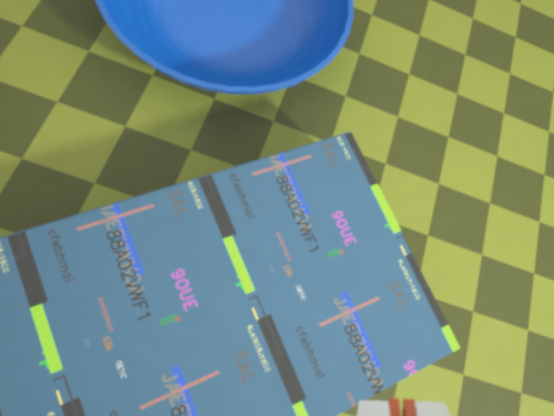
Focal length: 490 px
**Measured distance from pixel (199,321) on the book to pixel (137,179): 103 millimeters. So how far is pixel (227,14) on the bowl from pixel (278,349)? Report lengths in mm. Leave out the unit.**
228

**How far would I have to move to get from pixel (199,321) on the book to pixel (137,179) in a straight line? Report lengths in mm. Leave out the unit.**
103

